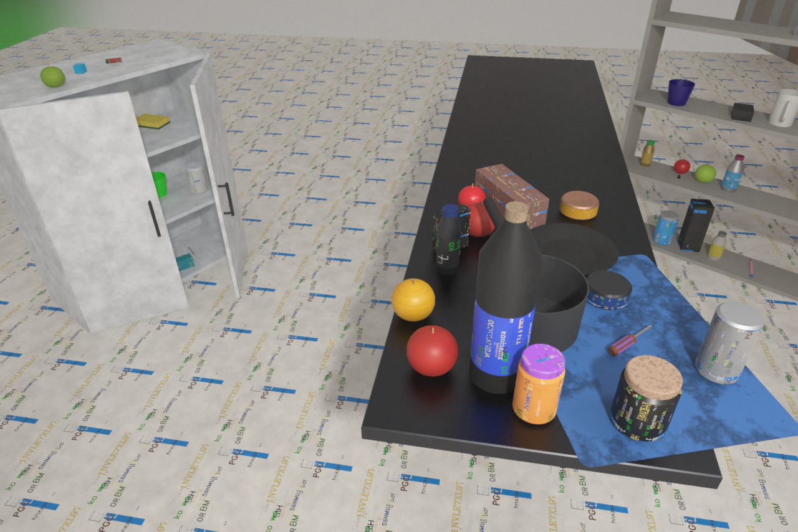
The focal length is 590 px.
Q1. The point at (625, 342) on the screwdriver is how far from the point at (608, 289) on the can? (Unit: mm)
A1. 124mm

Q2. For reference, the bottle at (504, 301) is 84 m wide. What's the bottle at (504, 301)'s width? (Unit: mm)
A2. About 84mm, going by the photo. Is 84 m a typo?

